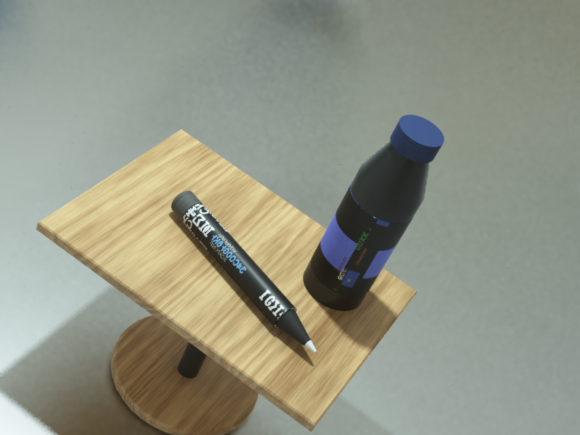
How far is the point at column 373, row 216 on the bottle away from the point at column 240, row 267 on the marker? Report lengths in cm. Looks like 9.4 cm.
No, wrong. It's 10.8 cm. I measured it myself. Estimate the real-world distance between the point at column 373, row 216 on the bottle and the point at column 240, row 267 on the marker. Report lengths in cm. Straight line: 10.8 cm.
